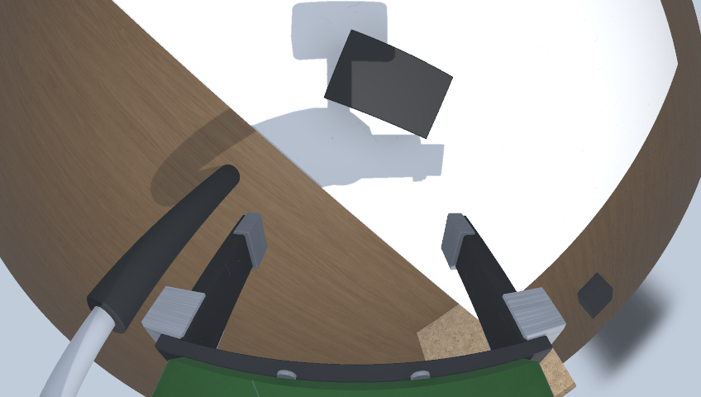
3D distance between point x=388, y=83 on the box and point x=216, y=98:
83 cm.
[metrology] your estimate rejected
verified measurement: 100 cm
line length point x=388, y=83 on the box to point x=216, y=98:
100 cm.
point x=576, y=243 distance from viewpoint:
142 cm.
